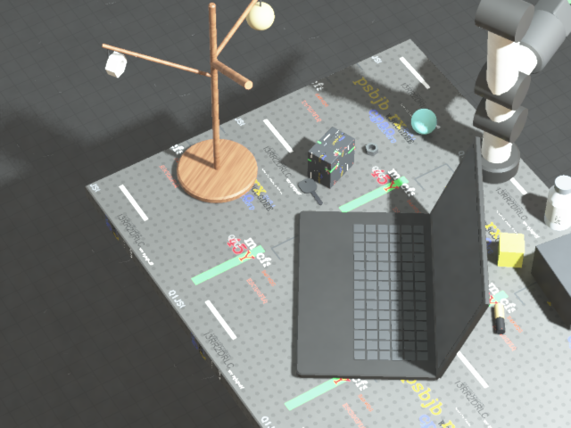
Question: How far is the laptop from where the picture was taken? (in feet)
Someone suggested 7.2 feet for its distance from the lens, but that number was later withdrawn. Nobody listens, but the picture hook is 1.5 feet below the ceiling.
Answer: about 9.9 feet

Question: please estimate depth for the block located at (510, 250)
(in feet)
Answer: about 9.9 feet

